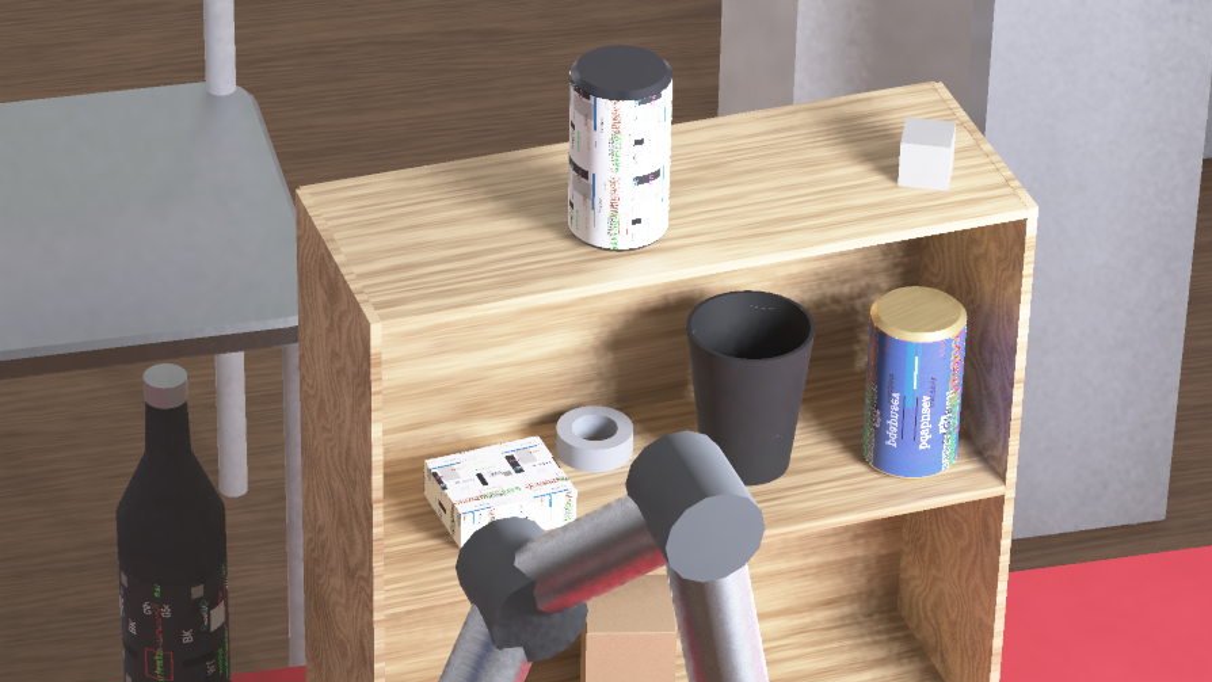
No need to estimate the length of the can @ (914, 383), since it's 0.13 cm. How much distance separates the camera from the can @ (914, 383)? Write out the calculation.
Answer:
0.13 cm can't be right, so I'll go by the picture.
Actual size ≈ 13.5 cm
Edge pixels: (908, 479), (920, 286)
Apparent size = √((920 − 908)² + (479 − 286)²) = 193 px
Focal length ≈ 4960 px
Distance = focal length × actual size / apparent size = 4960 × 13.5 / 193 = 346.9 cm
